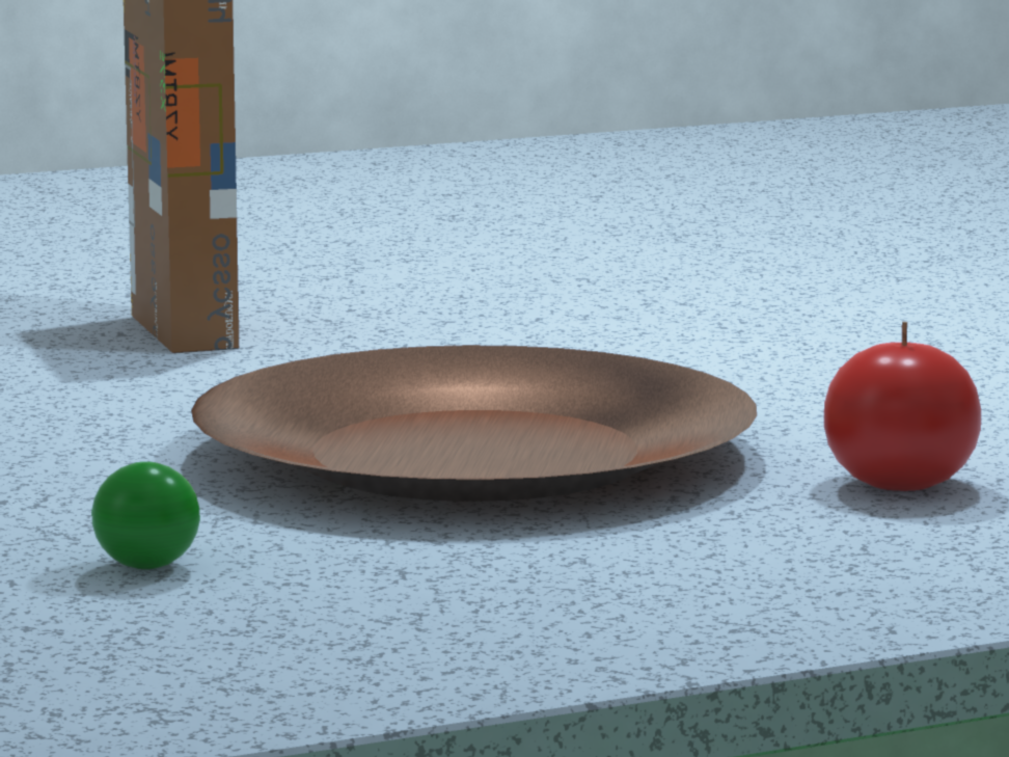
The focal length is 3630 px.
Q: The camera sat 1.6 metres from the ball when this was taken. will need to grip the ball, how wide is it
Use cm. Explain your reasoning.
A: Distance from the camera ≈ 160.0 cm (your figure)
Opposite edges: (107, 553), (183, 477)
Size in pixels = √((183 − 107)² + (553 − 477)²) = 107 px
True size = distance from the camera × size in pixels / focal length = 160.0 × 107 / 3630 = 4.7 cm
